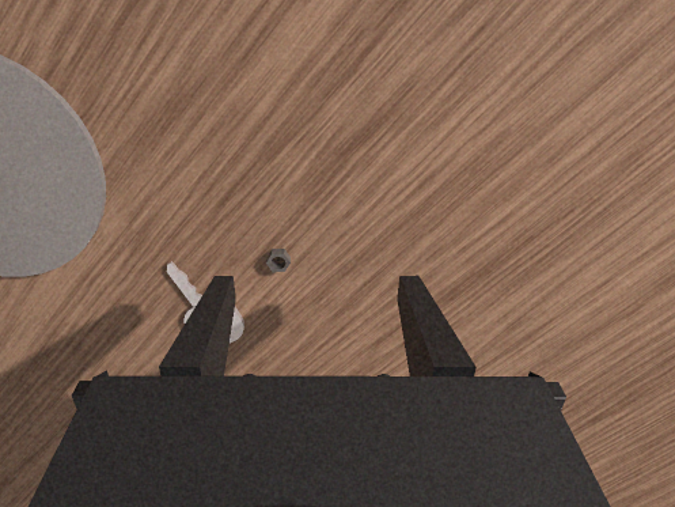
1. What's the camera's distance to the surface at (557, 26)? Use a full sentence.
The range from the camera to the surface at (557, 26) is 181mm.
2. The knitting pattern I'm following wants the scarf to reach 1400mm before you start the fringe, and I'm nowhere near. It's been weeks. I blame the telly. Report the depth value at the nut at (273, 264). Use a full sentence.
The distance from the camera to the nut at (273, 264) is 222mm.
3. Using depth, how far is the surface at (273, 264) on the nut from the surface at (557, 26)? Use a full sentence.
The surface at (273, 264) on the nut and the surface at (557, 26) are 147mm apart.
